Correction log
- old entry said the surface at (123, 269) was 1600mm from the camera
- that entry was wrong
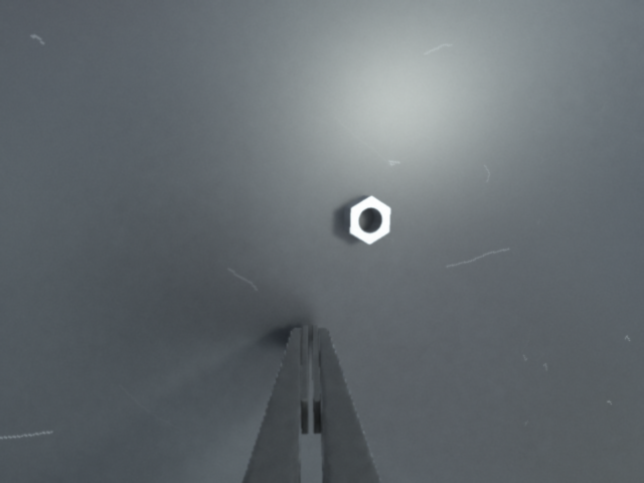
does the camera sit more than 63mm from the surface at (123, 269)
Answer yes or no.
yes

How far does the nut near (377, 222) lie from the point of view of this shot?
Looks like 107mm.

